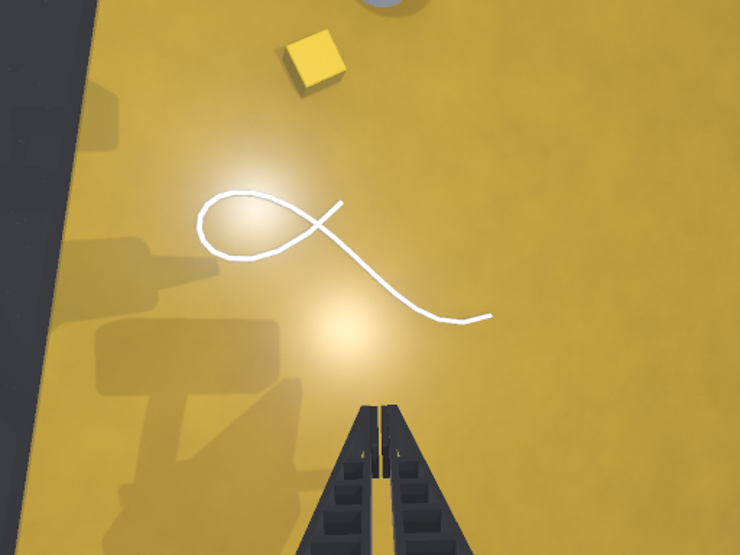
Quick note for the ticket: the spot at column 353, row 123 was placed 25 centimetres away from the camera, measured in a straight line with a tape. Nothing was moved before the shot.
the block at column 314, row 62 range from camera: 22.6 centimetres
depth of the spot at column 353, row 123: 25 centimetres
